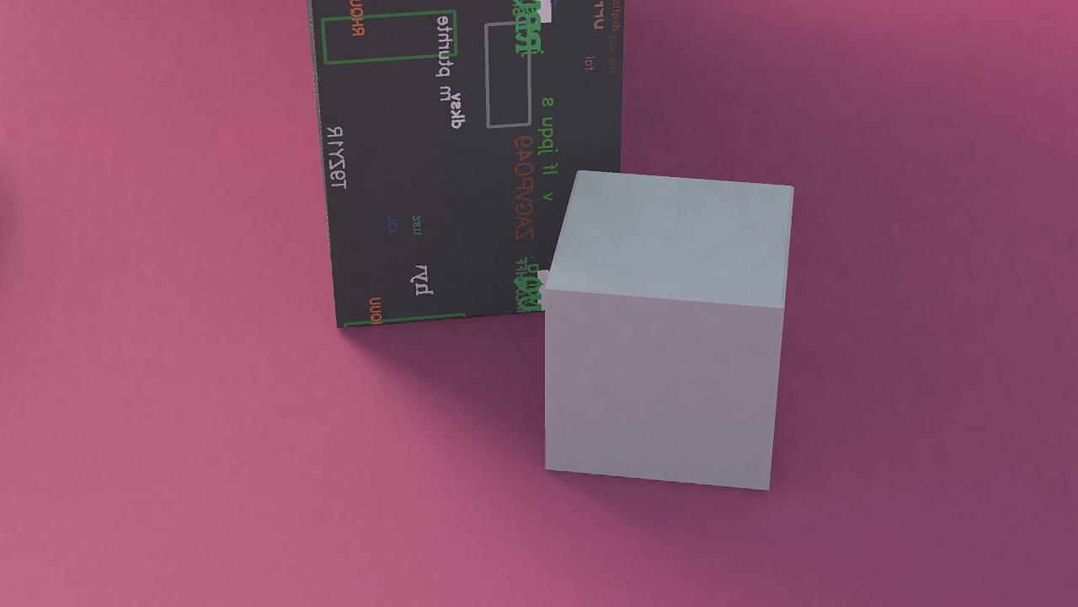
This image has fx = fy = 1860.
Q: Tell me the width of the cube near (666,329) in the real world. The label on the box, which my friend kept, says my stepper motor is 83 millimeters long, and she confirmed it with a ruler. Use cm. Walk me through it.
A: Depth ~ 28.4 cm
Edges: (545, 318), (781, 338)
Size in the image = sqrt((781 - 545)**2 + (338 - 318)**2) = 237 px
True size = depth * size in the image / focal length = 28.4 * 237 / 1860 = 3.6 cm
